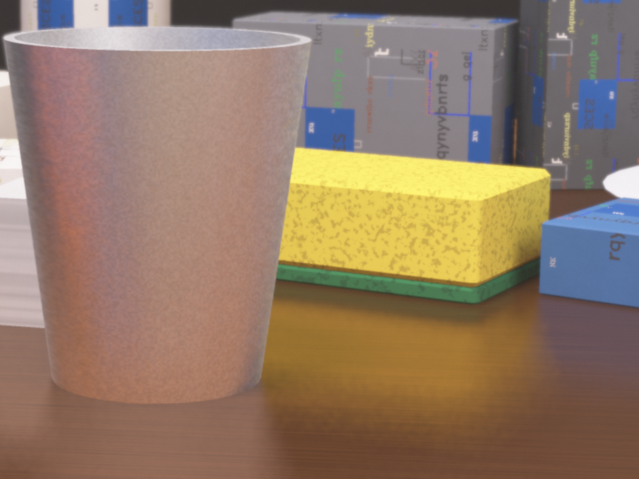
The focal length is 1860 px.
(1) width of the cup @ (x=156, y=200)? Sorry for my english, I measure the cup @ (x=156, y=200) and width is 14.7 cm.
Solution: 14.7 cm
